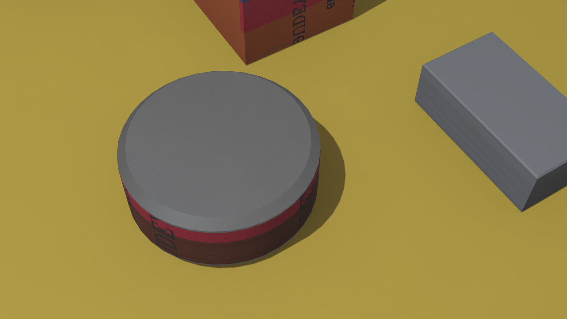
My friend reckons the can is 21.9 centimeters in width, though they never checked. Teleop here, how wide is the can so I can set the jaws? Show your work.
Distance from the camera ~ 30.2 cm
Opposite edges: (119, 172), (319, 164)
Size in pixels = sqrt((319 - 119)**2 + (172 - 164)**2) = 200 px
Focal length ~ 740 px
Actual size = distance from the camera * size in pixels / focal length = 30.2 * 200 / 740 = 8.2 cm
